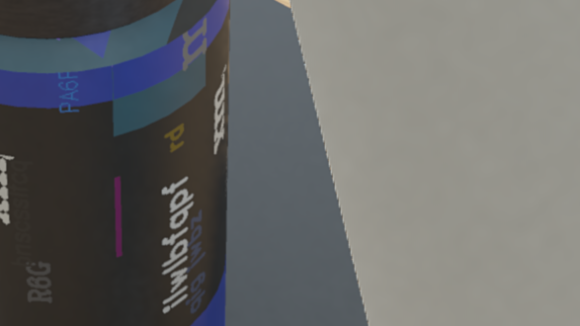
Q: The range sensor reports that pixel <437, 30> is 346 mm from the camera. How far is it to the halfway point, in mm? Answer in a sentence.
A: It works out to 173 mm.
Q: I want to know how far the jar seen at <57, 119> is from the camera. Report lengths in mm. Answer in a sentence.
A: The camera is 575 mm from the jar seen at <57, 119>.
